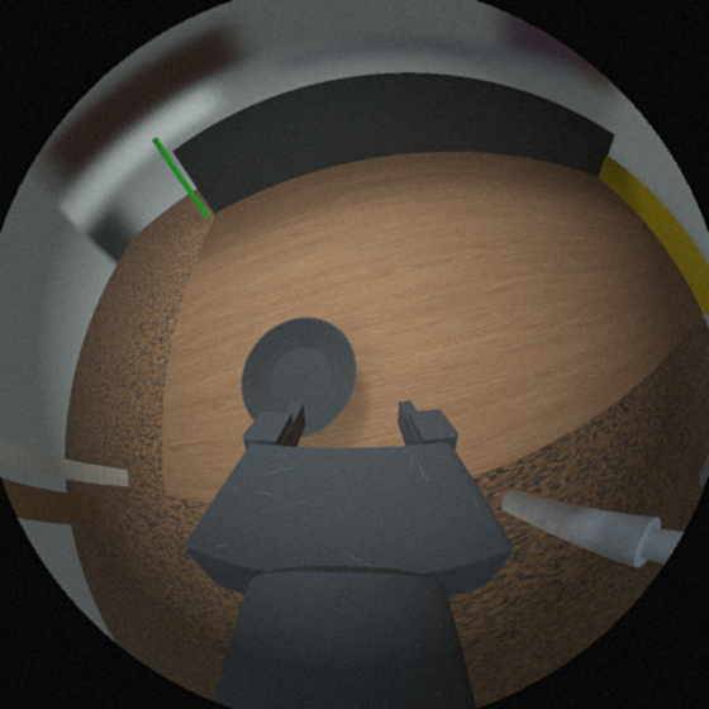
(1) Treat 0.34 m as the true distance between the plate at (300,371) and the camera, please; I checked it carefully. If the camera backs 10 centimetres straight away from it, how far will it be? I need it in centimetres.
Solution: 44 centimetres
